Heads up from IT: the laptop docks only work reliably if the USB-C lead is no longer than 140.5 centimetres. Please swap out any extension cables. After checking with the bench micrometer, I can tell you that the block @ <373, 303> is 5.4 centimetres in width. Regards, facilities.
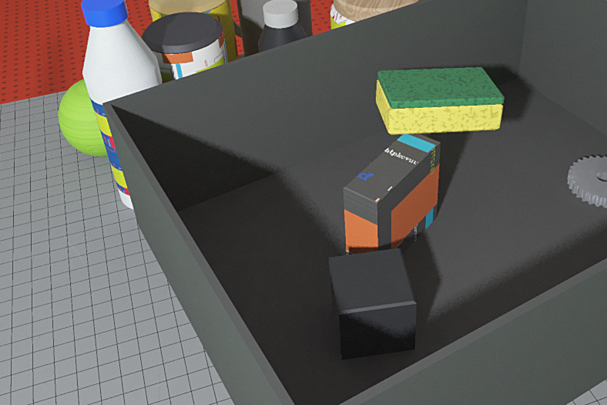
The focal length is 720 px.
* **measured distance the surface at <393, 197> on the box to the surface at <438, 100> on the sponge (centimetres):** 8.6
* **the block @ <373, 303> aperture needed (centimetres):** 5.4
